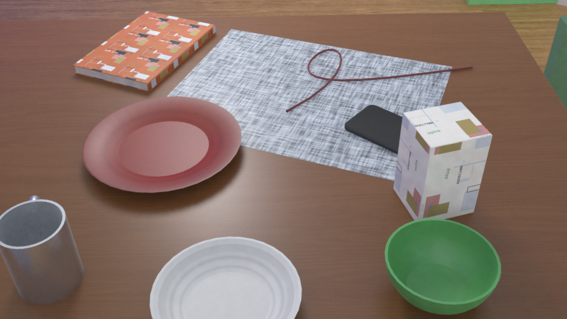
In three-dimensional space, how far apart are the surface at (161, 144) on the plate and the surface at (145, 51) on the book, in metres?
0.257

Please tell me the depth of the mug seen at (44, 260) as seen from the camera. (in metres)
0.633

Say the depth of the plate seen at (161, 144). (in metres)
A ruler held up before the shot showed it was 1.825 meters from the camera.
1.825

